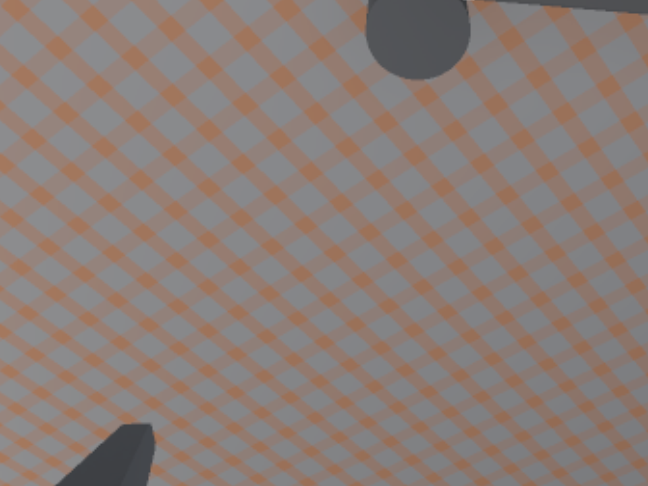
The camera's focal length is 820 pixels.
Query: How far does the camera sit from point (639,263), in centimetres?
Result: About 26 cm.
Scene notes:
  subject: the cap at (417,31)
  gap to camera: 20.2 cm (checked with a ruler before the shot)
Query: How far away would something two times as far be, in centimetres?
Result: 40.4 cm.
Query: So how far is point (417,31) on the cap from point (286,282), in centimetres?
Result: About 10.5 cm.
